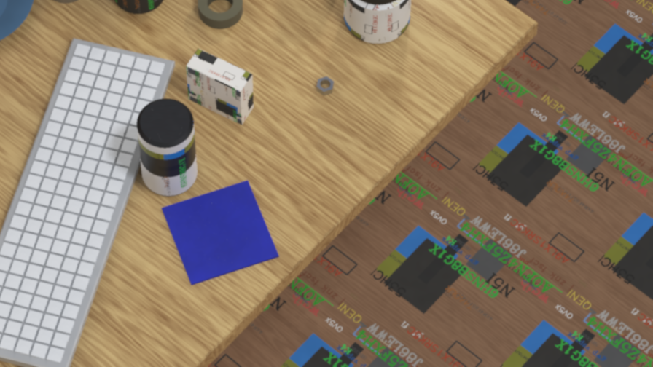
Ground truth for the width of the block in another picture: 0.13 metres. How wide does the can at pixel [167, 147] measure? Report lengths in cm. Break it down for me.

Depth ≈ 319.0 cm
Endpoints: (139, 149), (194, 144)
Span in the image = √((194 − 139)² + (149 − 144)²) = 55 px
Focal length ≈ 2760 px
Actual span = depth × span in the image ÷ focal length = 319.0 × 55 ÷ 2760 = 6.4 cm
